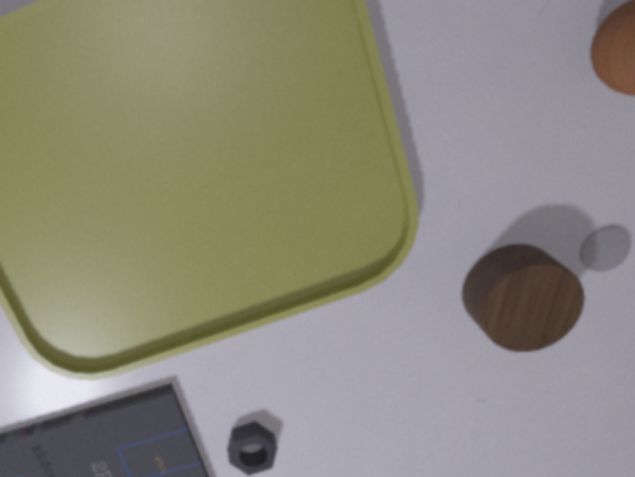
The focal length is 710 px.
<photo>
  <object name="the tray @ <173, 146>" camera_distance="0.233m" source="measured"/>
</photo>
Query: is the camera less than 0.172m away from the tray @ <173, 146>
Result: no
